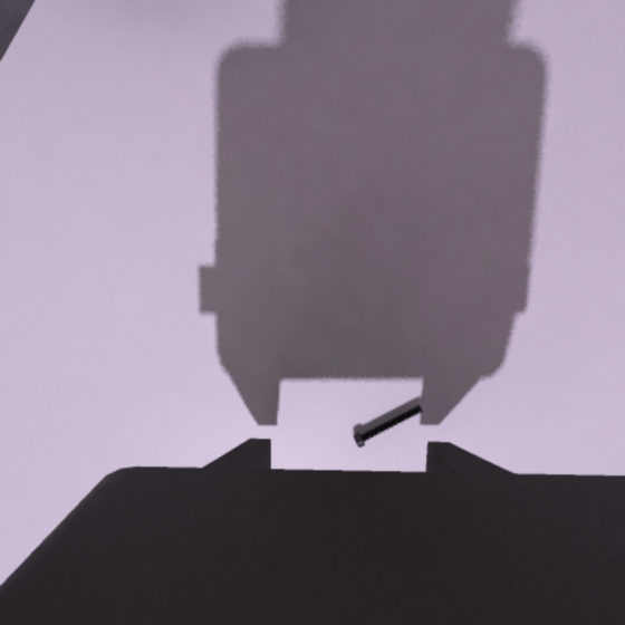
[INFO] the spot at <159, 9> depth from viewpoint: 111 millimetres
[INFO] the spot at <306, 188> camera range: 118 millimetres
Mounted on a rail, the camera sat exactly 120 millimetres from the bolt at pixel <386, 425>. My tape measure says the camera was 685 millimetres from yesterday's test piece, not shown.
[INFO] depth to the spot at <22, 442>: 124 millimetres
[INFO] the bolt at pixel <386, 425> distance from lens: 120 millimetres
